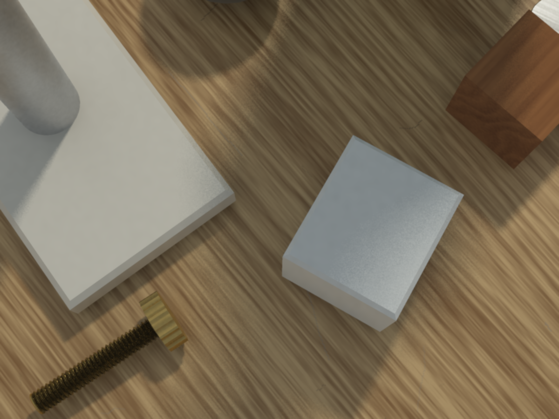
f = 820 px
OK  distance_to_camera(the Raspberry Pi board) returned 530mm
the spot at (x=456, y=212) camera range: 284mm
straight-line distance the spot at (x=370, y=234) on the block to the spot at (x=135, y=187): 81mm
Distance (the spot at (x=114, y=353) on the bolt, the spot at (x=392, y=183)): 103mm
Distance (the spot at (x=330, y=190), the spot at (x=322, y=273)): 25mm
